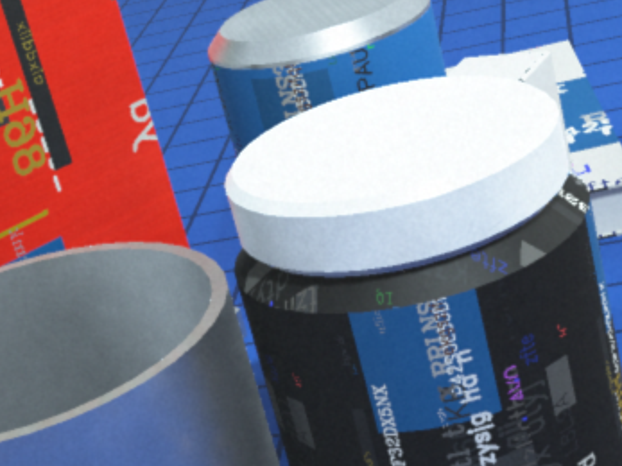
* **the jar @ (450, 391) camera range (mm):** 285
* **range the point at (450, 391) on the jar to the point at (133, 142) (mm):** 283
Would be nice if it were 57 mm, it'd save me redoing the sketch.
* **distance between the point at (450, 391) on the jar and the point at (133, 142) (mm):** 283
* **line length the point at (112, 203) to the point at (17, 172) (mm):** 40
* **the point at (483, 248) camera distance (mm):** 283
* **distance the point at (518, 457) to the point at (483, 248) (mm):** 41
